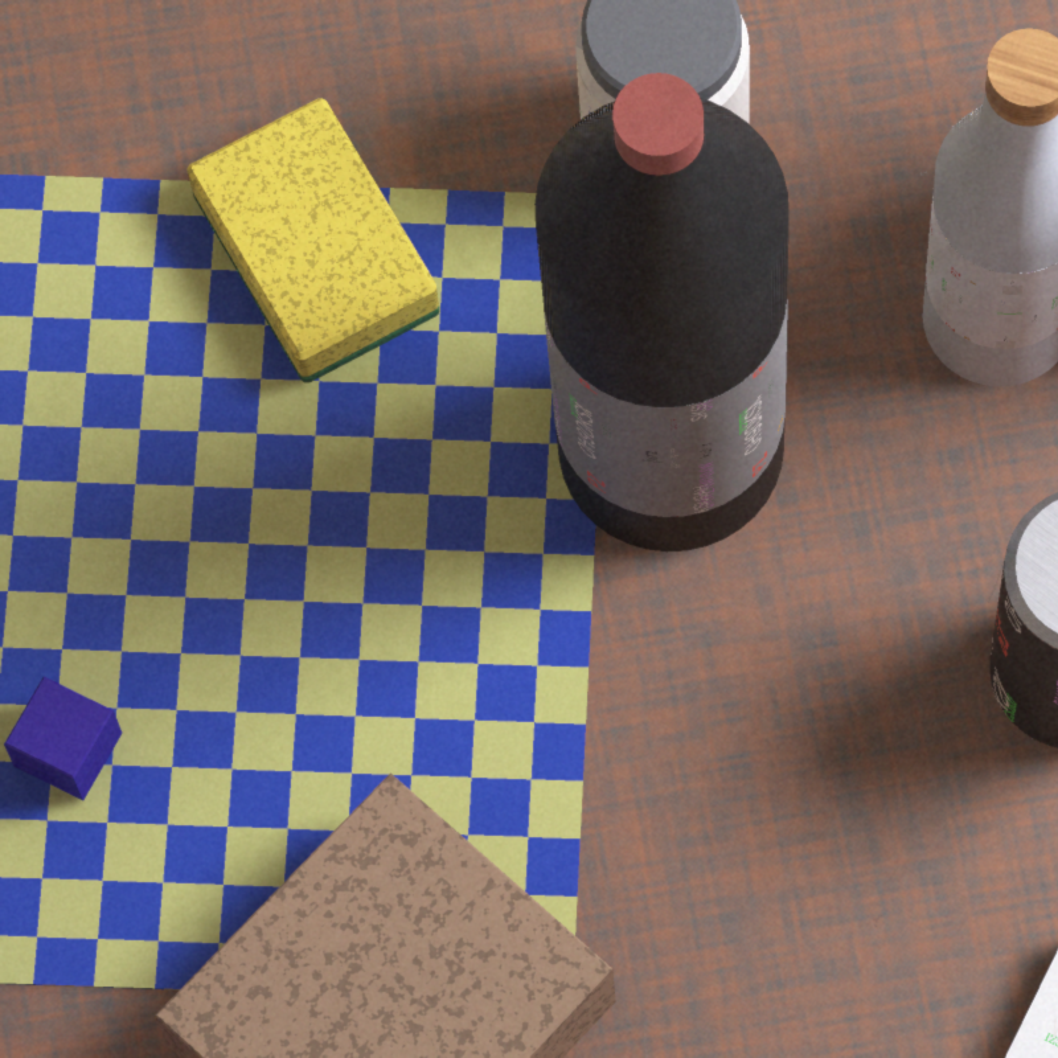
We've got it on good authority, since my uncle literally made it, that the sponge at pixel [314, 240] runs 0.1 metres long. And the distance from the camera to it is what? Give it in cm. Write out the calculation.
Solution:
Actual span: about 10.0 cm (given)
Edge pixels: (251, 132), (377, 347)
Span in the image = sqrt((377 - 251)^2 + (347 - 132)^2) = 249 px
Focal length: about 5030 px
Depth = focal length * actual span / span in the image = 5030 * 10.0 / 249 = 202.0 cm
